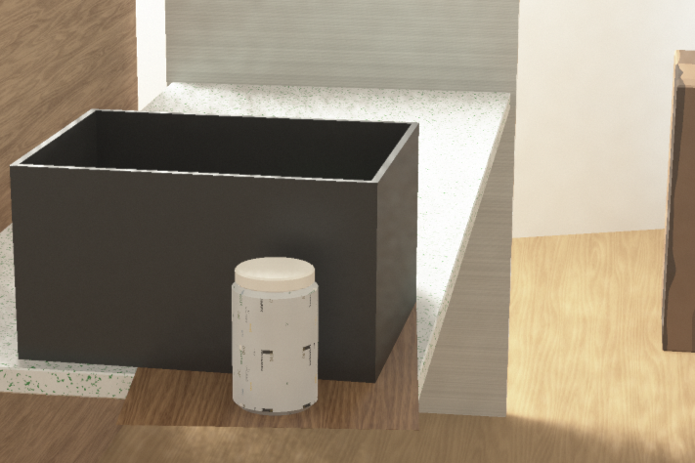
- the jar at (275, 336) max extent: 16 cm
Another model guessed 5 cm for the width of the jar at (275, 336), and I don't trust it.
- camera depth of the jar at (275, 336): 205 cm
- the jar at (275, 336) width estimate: 9 cm
